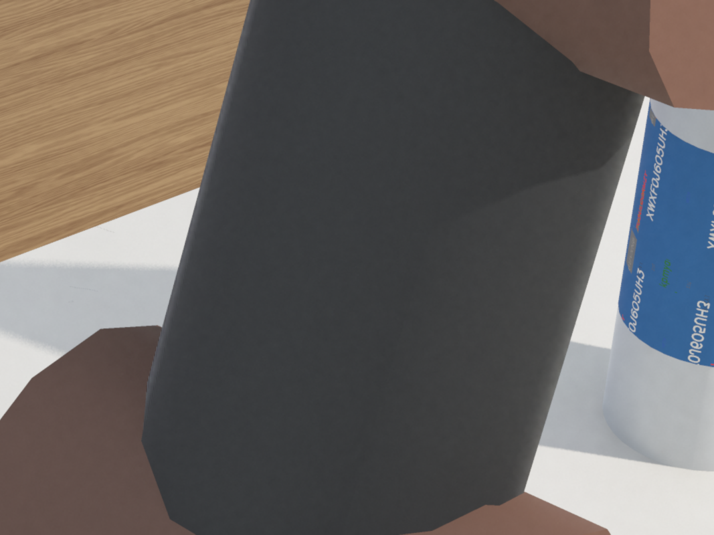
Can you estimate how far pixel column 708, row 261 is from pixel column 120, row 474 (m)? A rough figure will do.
0.41
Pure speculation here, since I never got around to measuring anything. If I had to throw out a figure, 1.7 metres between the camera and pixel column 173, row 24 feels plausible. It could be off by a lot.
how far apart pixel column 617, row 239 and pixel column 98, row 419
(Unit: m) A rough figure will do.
0.55
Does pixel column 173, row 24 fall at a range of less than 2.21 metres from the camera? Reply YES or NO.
NO
